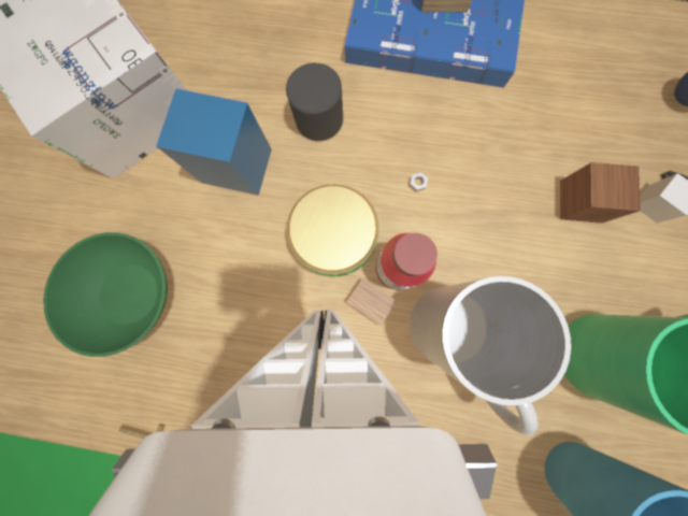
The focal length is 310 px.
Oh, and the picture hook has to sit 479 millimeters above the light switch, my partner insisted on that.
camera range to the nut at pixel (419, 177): 313 millimeters
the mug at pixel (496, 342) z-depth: 266 millimeters
